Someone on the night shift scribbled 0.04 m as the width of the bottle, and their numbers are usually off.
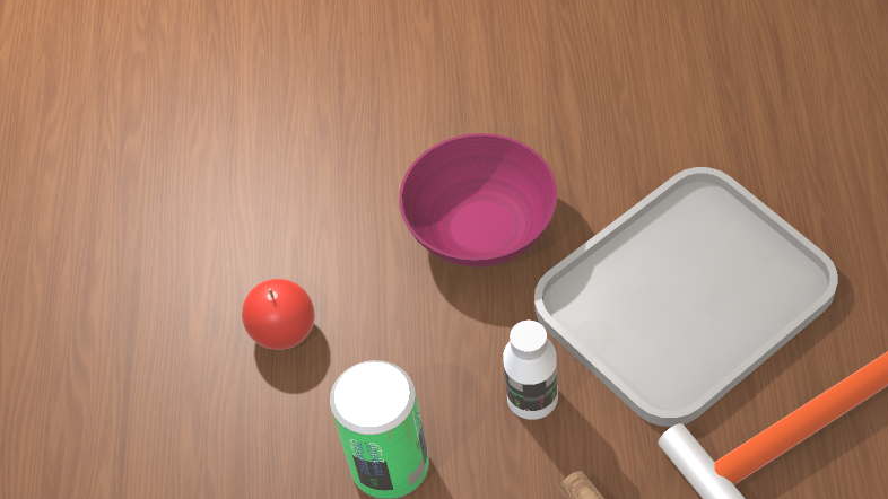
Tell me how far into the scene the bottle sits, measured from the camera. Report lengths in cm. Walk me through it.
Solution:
Actual size ≈ 4.3 cm
Endpoints: (504, 371), (556, 369)
Size in the image = √((556 - 504)² + (371 - 369)²) = 52 px
Focal length ≈ 1500 px
Depth = focal length · actual size / size in the image = 1500 · 4.3 / 52 = 124.0 cm
